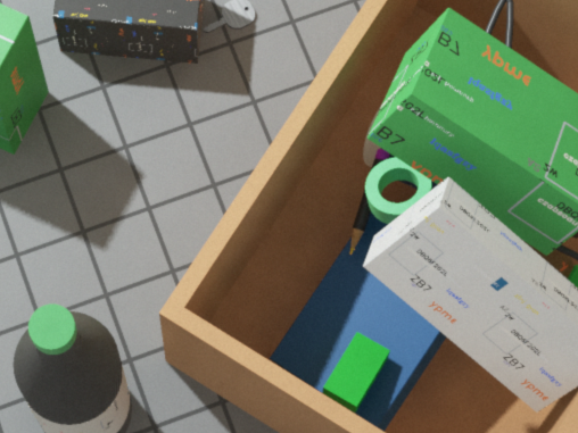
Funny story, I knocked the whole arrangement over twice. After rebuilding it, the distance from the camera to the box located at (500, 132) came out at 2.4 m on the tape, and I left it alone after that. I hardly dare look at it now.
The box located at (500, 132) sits 2.4 m from the camera.
